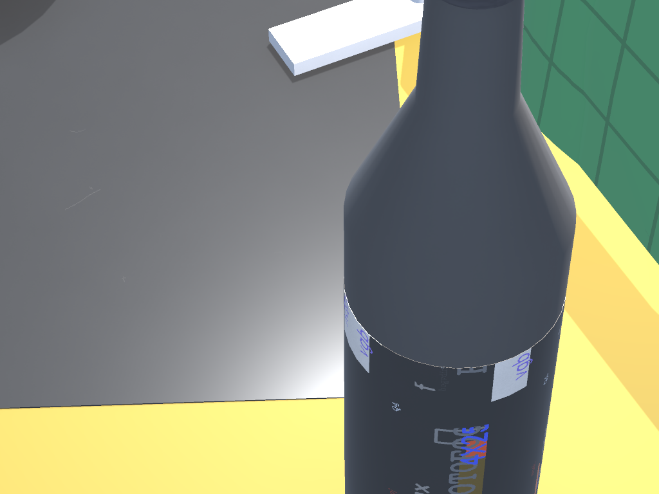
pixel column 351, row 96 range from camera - 87.4 cm.
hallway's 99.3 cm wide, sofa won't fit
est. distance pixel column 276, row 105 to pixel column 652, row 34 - 24.1 cm.
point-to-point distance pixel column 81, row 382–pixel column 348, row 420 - 16.3 cm.
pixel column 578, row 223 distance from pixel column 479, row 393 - 25 cm.
